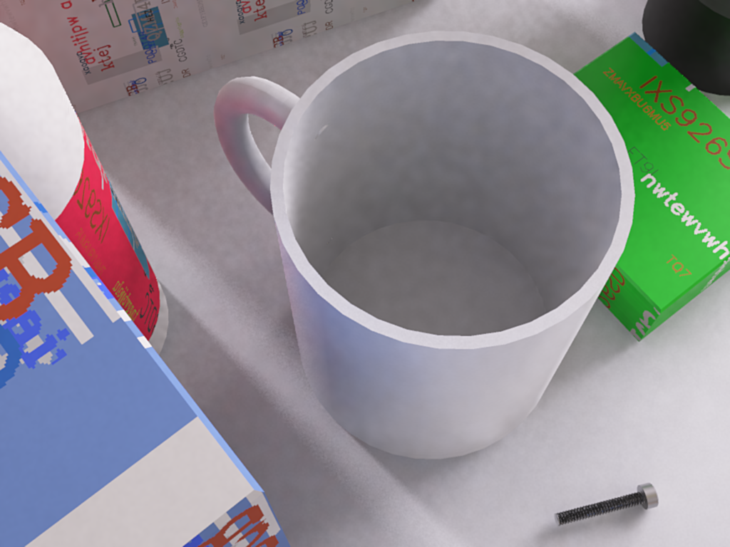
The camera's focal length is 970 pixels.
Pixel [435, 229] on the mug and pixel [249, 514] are 22.3 cm apart.
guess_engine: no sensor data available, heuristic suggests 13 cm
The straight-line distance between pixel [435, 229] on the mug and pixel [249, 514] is 22.3 cm.
